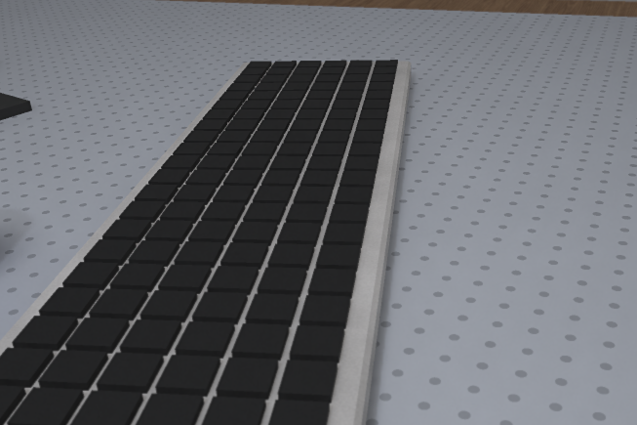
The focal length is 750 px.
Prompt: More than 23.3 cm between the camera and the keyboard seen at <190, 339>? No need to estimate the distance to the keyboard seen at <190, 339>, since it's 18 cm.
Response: no

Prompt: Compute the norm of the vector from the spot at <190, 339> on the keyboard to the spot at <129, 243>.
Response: It comes to 5.7 cm.

